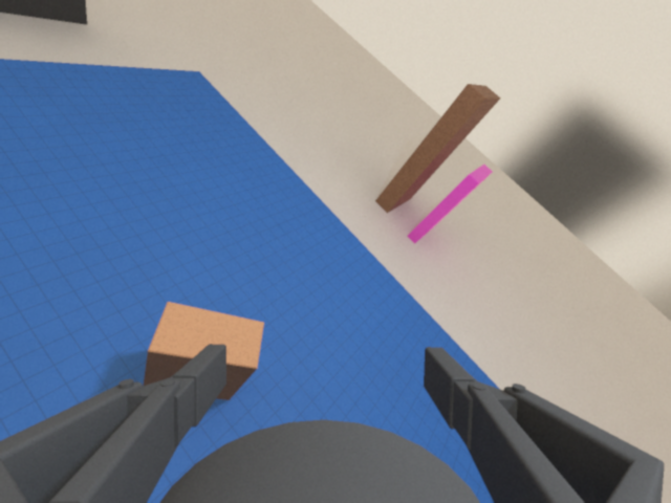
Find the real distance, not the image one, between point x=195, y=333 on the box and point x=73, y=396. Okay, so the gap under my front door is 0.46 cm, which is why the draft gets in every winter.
approximately 11.8 cm

